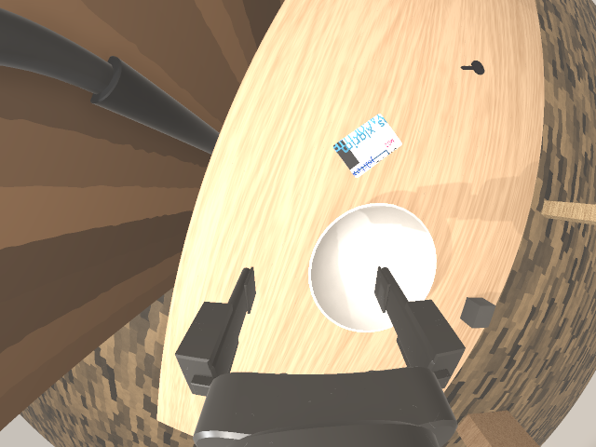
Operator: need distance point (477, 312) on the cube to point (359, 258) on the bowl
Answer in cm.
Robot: around 21.9 cm
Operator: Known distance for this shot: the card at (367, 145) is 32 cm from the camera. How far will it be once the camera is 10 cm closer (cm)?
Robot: 22 cm
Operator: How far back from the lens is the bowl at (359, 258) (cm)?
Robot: around 33.4 cm
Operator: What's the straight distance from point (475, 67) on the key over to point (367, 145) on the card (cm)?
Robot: around 26.2 cm
